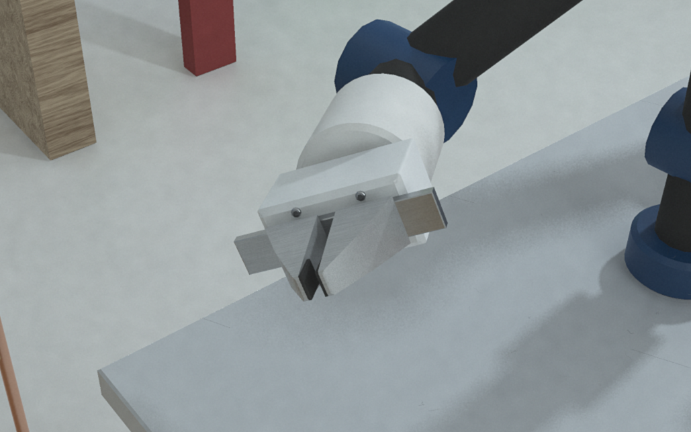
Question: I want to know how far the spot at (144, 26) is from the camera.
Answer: about 2.824 m

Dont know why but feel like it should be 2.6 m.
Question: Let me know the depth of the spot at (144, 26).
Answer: about 2.824 m

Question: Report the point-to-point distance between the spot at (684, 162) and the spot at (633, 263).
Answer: about 0.102 m

